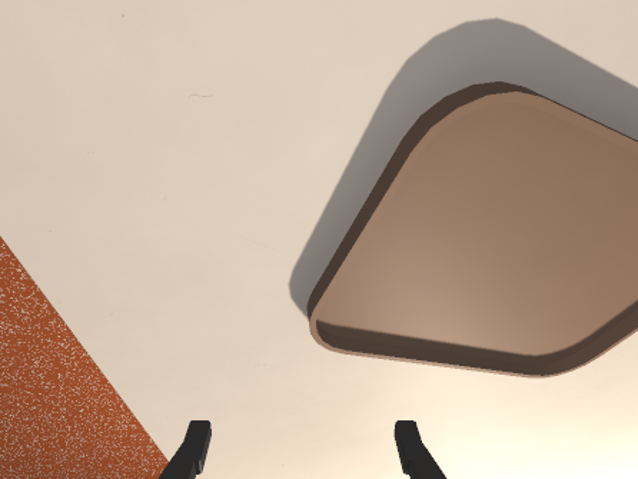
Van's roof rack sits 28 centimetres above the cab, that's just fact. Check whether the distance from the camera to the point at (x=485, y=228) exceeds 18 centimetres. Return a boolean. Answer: True
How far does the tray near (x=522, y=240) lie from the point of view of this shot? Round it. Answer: 25 centimetres.
